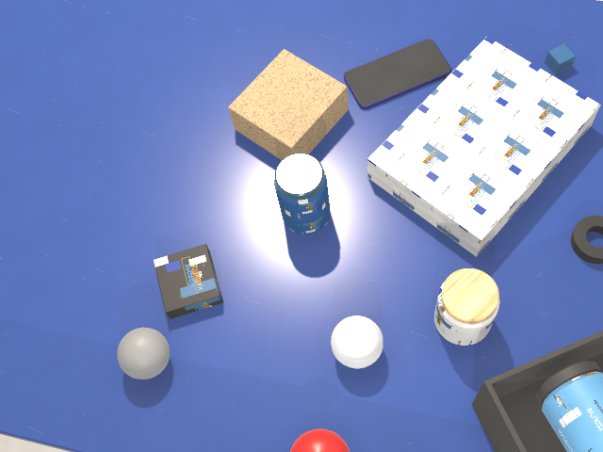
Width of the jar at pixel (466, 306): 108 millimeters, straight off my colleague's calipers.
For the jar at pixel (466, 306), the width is 108 millimeters.
